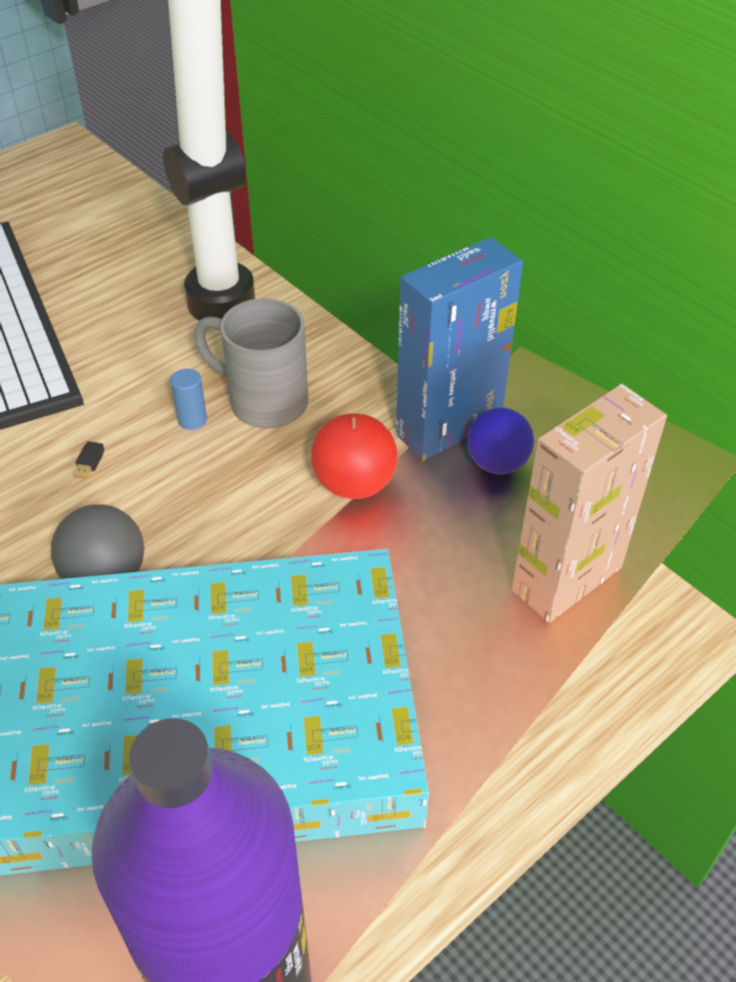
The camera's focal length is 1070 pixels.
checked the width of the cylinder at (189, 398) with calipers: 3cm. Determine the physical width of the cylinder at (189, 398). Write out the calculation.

Actual span ~ 3.0 cm (given)
No estimate is needed, so the answer is 3.0 cm.
